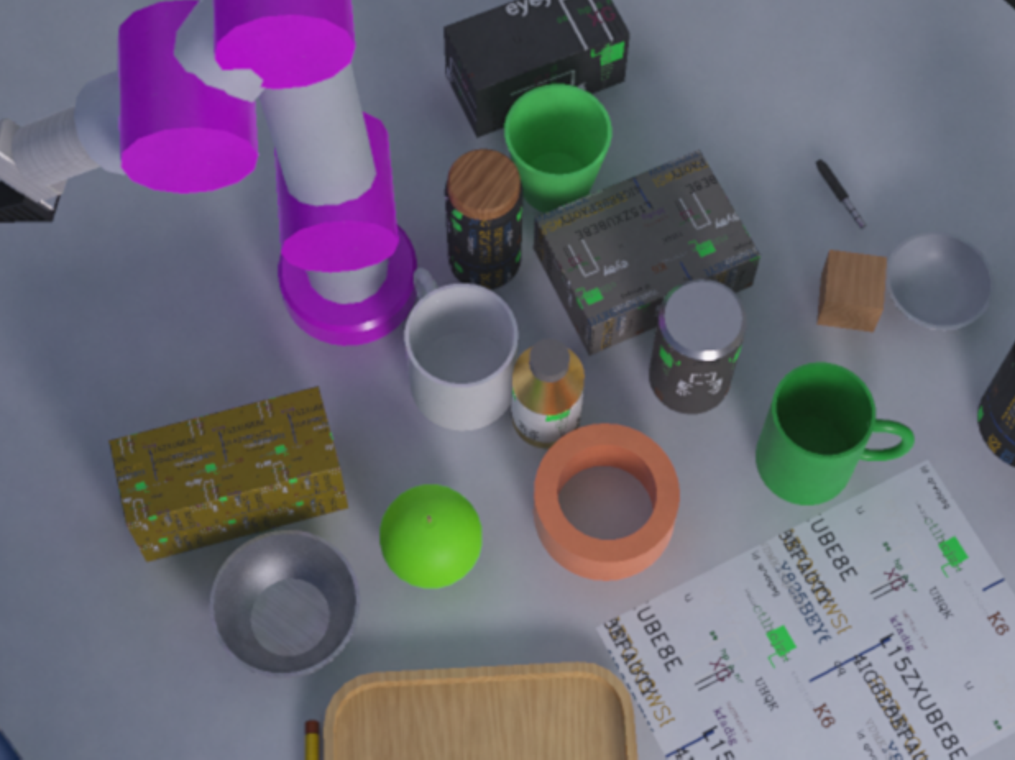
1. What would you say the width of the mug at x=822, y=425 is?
About 11 centimeters.
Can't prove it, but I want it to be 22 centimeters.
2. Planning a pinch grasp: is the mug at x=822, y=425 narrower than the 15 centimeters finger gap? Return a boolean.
True
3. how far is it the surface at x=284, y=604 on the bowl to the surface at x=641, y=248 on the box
About 39 centimeters.
